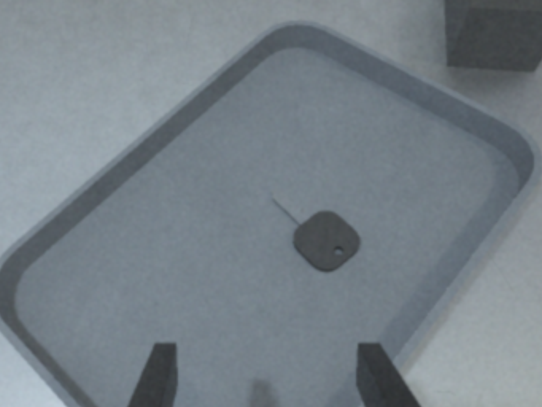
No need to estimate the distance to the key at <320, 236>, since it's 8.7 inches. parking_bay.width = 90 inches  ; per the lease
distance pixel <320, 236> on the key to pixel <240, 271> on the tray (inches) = 1.4
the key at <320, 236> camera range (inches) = 8.7
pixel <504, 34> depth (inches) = 10.2
